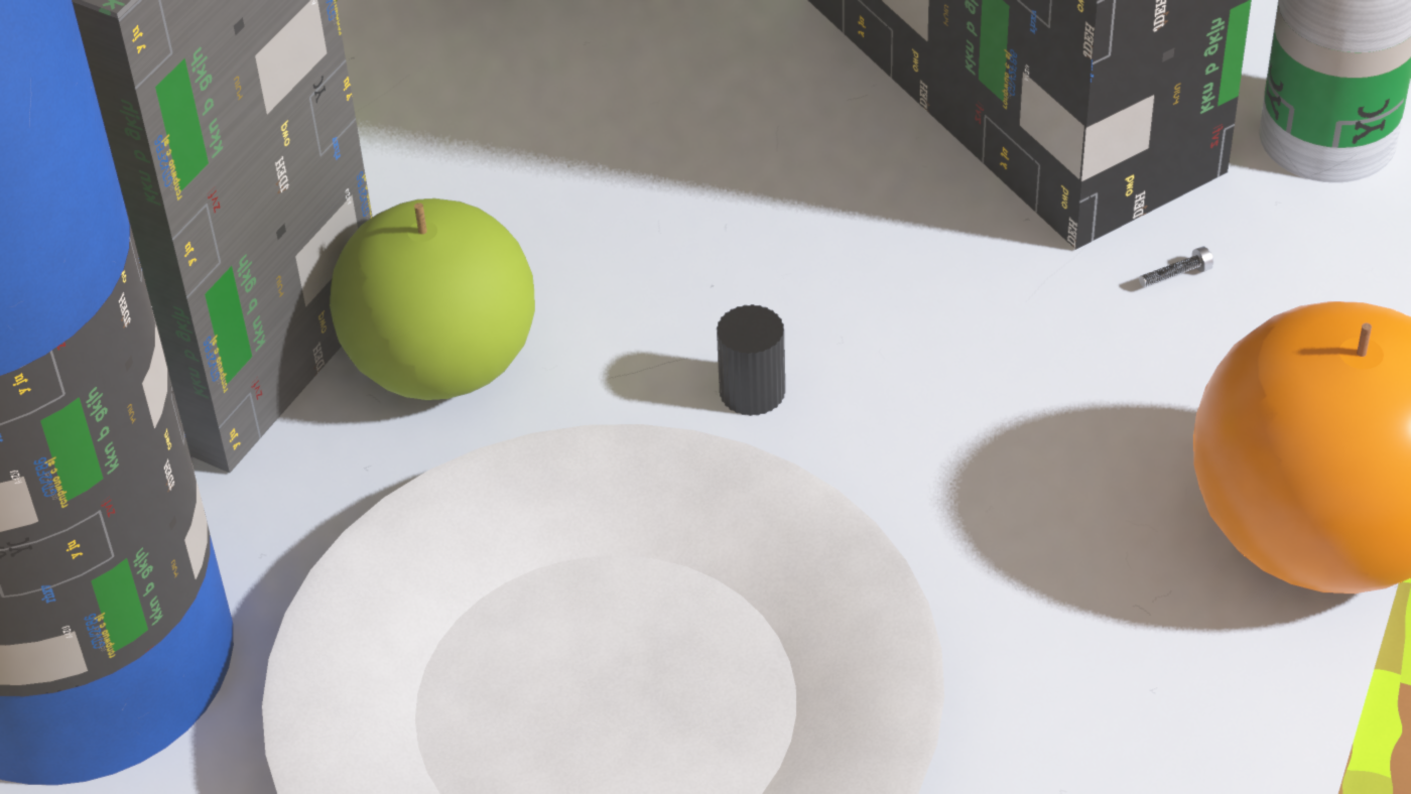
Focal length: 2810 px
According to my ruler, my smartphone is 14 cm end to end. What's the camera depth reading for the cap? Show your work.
True size: about 1.9 cm
Endpoints: (718, 360), (784, 359)
Size in pixels = sqrt((784 - 718)^2 + (360 - 359)^2) = 66 px
Distance = focal length * true size / size in pixels = 2810 * 1.9 / 66 = 80.9 cm
